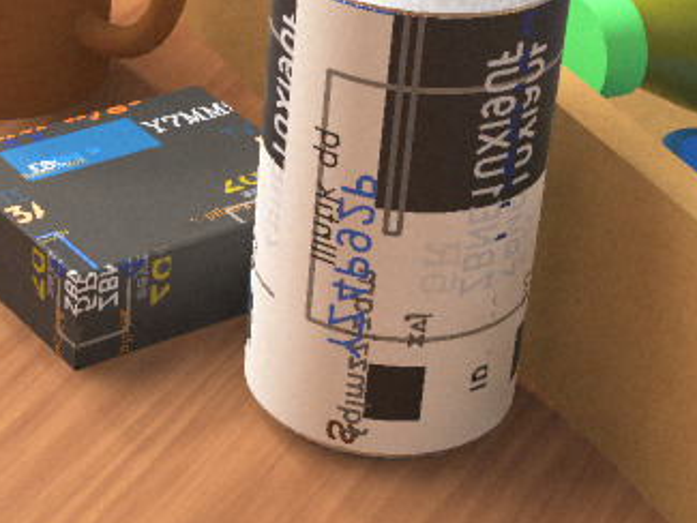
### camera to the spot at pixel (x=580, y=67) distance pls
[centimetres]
60.2 cm.

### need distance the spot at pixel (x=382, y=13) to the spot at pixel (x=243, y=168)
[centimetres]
12.8 cm.

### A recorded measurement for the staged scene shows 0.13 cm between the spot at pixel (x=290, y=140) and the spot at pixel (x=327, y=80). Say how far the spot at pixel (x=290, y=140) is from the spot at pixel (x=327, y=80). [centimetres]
0.13 cm can't be right. It looks like about 2.1 cm.

